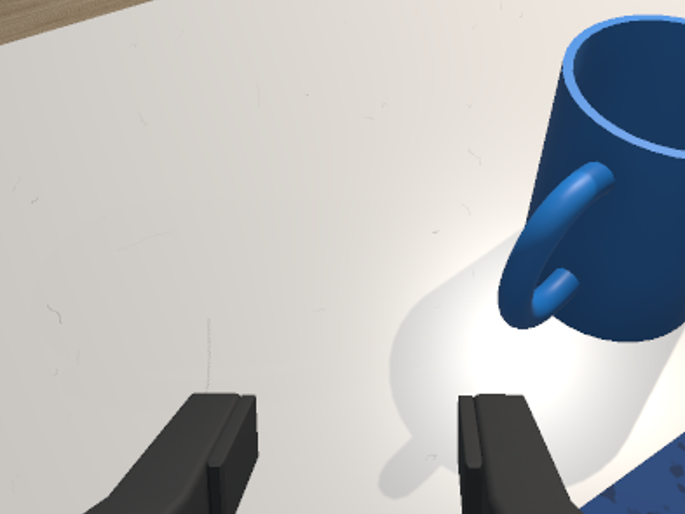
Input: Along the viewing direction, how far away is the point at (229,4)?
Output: The z-distance from the camera to the point at (229,4) is 38.5 cm.
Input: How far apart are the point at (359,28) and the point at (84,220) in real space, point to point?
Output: Straight-line distance, the point at (359,28) to the point at (84,220): 16.1 cm.
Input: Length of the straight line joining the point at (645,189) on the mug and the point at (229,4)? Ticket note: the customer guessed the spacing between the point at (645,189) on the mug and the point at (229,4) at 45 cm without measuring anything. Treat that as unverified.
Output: The Euclidean distance from the point at (645,189) on the mug to the point at (229,4) measures 25.5 cm.
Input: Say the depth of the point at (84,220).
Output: The z-distance from the camera to the point at (84,220) is 29.6 cm.
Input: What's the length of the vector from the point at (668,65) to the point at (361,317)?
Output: Straight-line distance, the point at (668,65) to the point at (361,317): 13.2 cm.
